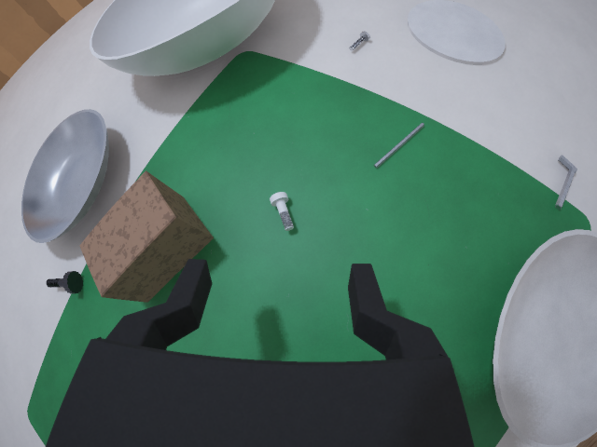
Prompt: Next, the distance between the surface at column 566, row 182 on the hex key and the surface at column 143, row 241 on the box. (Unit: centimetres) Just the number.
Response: 28.1

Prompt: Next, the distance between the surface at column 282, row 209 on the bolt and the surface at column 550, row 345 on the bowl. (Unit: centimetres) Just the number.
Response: 19.6

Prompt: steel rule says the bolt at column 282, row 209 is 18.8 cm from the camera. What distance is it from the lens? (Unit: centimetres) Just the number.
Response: 18.8

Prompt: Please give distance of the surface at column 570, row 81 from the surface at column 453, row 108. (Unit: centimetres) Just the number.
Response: 14.8

